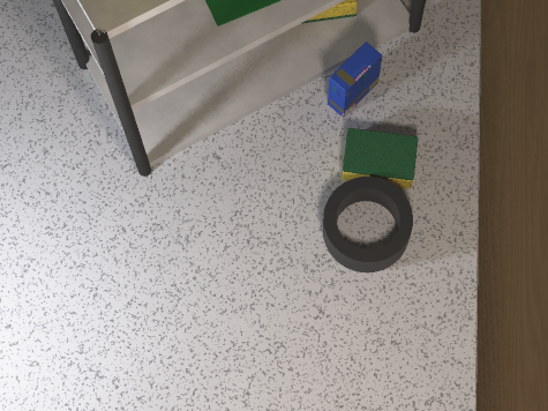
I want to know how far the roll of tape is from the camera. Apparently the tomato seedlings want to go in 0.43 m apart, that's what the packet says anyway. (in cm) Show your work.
Actual size ≈ 10.6 cm
Edges: (323, 224), (412, 224)
Size in the image = 412 − 323 = 89 px
Focal length ≈ 1240 px
Distance from the camera = focal length × actual size / size in the image = 1240 × 10.6 / 89 = 147.7 cm
